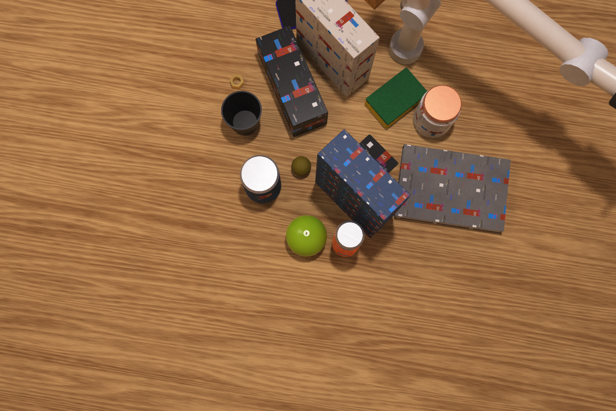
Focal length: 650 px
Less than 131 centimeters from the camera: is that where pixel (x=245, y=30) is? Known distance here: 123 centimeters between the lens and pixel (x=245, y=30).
yes
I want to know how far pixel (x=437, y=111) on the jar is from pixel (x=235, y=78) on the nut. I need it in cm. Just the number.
38
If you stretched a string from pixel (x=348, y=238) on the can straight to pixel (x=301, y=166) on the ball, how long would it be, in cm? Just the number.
18
